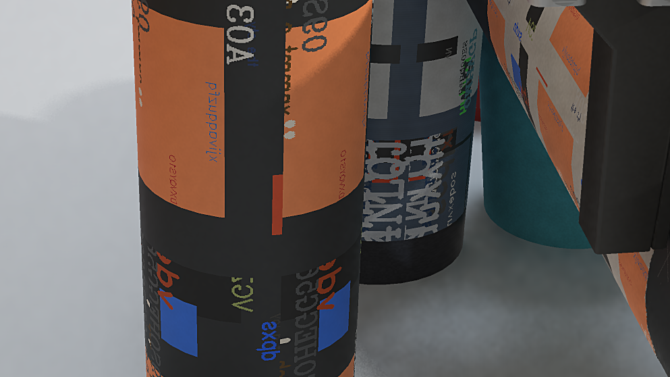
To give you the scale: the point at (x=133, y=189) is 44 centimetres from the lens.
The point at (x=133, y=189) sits 44 centimetres from the camera.
